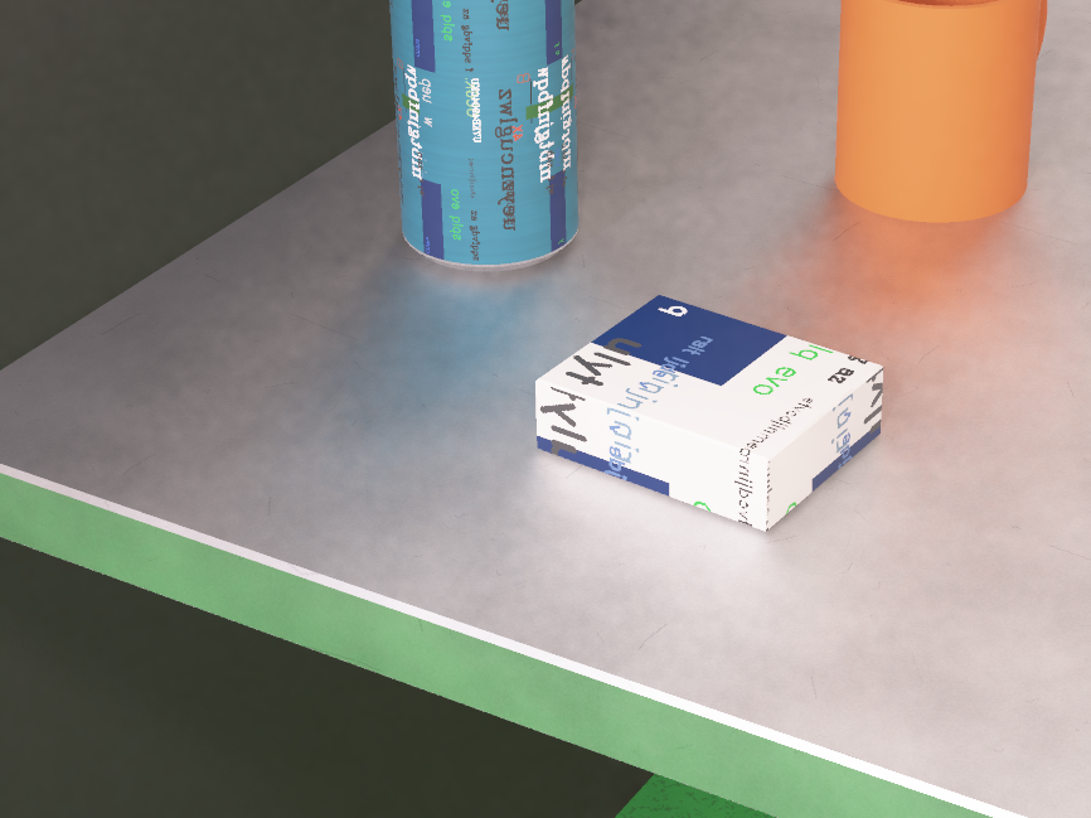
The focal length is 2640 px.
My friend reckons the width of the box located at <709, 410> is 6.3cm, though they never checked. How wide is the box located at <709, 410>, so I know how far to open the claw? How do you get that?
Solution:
Distance ≈ 84.9 cm
Edges: (559, 364), (851, 457)
Apparent size = √((851 - 559)² + (457 - 364)²) = 306 px
True size = distance · apparent size / focal length = 84.9 · 306 / 2640 = 9.8 cm
